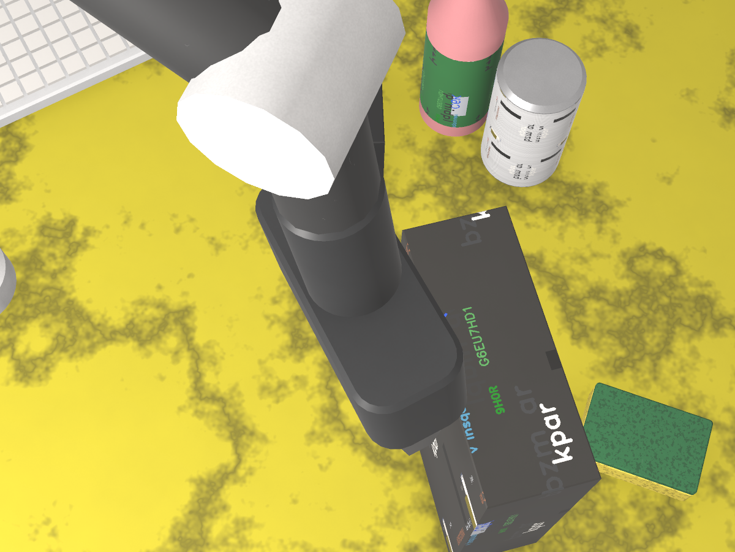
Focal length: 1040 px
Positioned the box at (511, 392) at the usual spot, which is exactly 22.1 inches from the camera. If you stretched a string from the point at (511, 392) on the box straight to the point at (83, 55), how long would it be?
about 20.7 inches
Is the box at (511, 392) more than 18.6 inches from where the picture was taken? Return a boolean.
true
